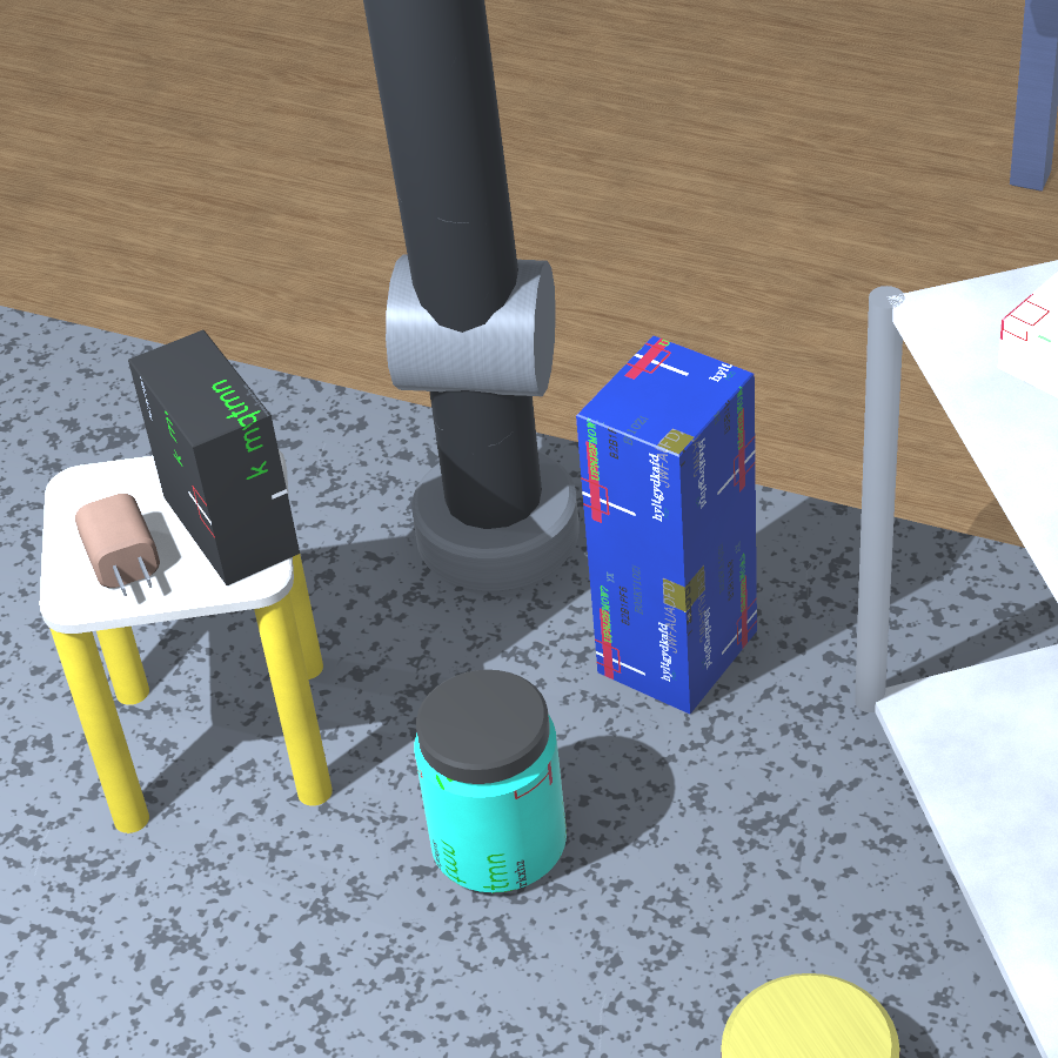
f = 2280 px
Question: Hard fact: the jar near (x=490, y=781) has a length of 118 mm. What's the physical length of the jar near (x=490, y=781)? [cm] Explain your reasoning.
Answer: Physical size = 11.8 cm (from the question)
There's nothing to calculate: the length is 11.8 cm.
